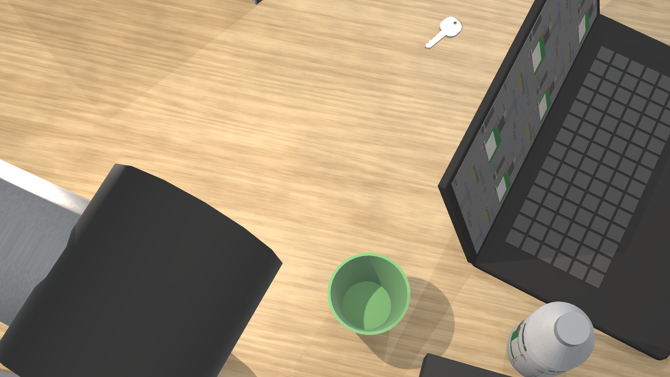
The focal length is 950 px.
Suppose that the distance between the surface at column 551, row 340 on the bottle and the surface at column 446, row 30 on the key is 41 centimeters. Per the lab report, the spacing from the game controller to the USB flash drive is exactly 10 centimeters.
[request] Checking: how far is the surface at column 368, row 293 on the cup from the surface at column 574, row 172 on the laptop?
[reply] 26.7 centimeters
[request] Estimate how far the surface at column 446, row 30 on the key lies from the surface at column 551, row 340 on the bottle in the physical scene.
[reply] 41 centimeters
